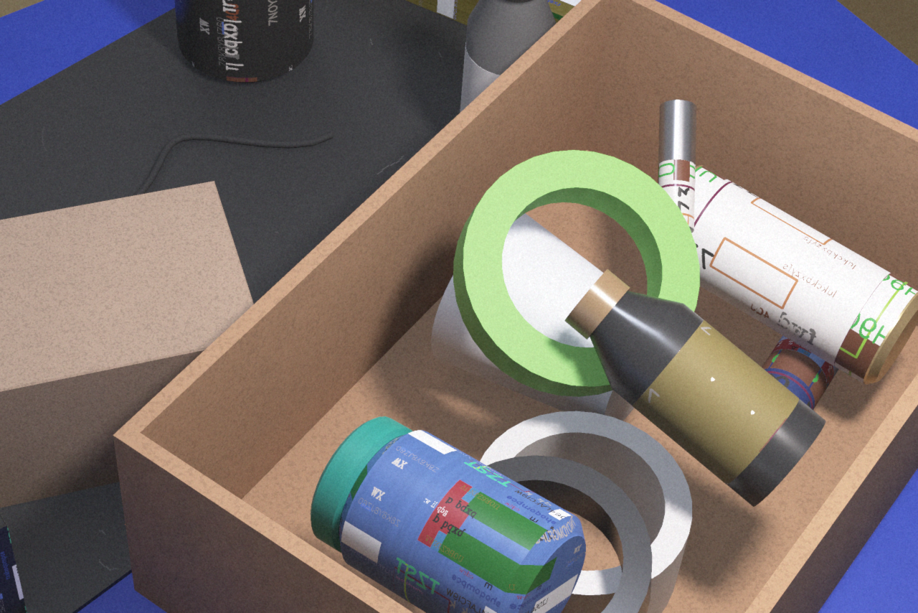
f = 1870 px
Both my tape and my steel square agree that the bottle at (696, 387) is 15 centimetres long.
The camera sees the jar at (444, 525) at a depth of 95.8 centimetres.
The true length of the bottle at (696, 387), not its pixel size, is 15 centimetres.
